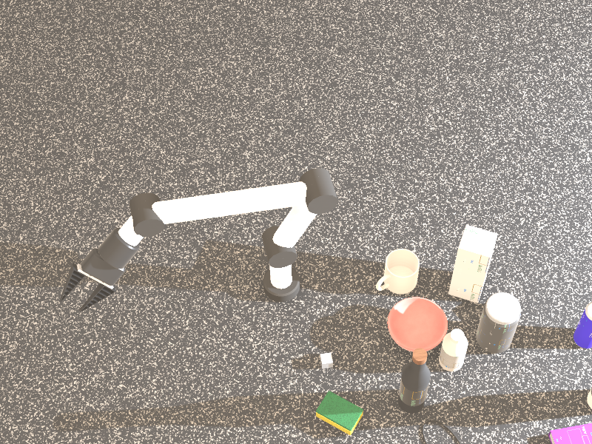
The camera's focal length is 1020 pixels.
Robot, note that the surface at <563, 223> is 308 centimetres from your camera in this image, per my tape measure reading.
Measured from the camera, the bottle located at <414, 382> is 260 centimetres away.
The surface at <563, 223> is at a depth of 308 centimetres.
